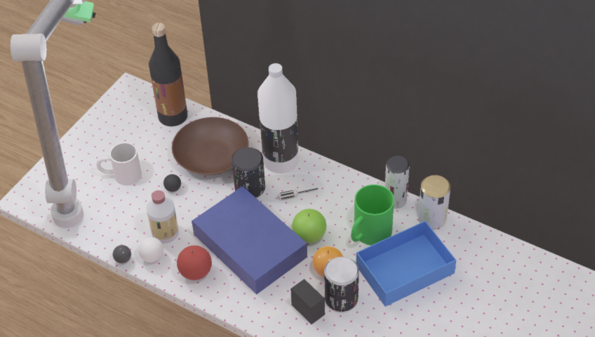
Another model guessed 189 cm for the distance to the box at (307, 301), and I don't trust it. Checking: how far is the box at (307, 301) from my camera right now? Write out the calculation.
Real size ≈ 8.9 cm
Endpoints: (293, 287), (322, 315)
Size in pixels = √((322 − 293)² + (315 − 287)²) = 40 px
Focal length ≈ 1100 px
Depth = focal length × real size / size in pixels = 1100 × 8.9 / 40 = 244.8 cm
